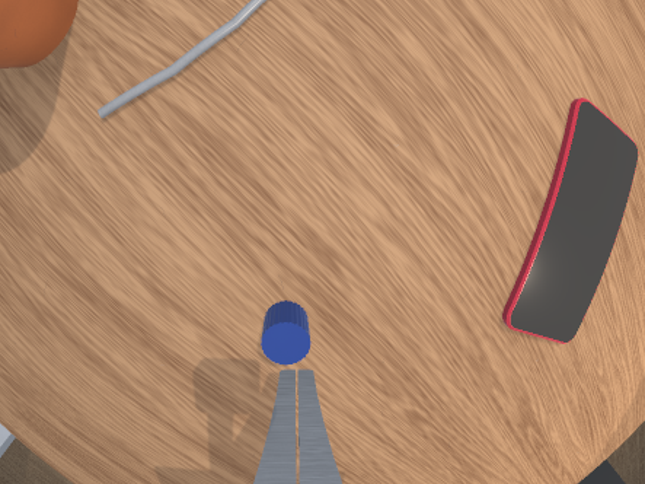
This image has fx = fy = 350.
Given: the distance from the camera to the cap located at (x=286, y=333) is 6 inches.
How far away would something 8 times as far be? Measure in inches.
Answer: It works out to 48 inches.
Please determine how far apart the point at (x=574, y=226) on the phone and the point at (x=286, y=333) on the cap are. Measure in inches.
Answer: 7 inches
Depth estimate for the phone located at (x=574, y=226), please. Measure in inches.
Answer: 7 inches from the camera.
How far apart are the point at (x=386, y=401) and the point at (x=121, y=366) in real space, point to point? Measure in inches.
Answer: Straight line: 6 inches.
